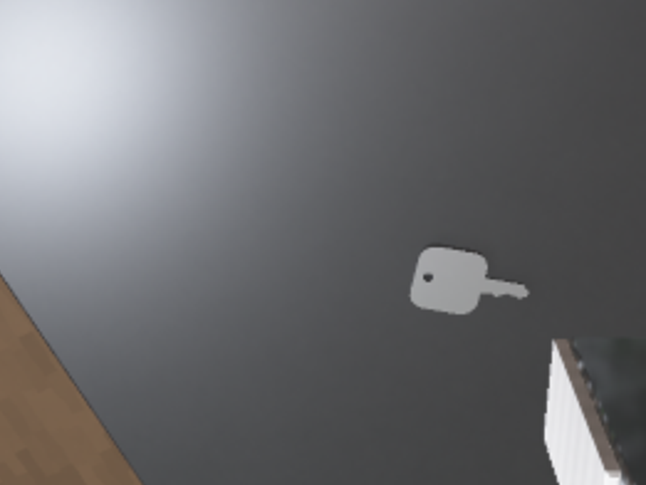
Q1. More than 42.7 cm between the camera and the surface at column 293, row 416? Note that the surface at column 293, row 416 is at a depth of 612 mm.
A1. Yes.

